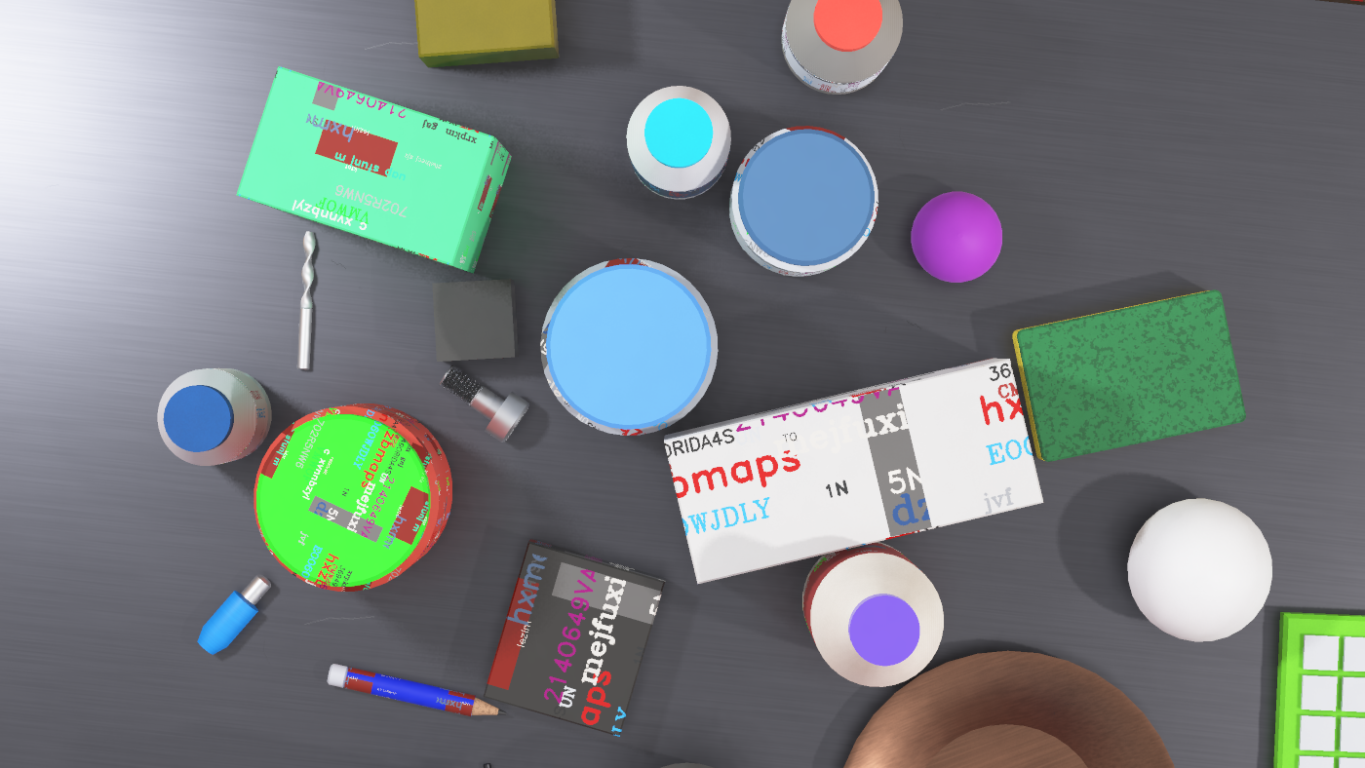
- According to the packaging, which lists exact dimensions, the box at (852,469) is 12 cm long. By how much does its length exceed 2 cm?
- 10 cm.
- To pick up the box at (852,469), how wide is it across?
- Around 5 cm.
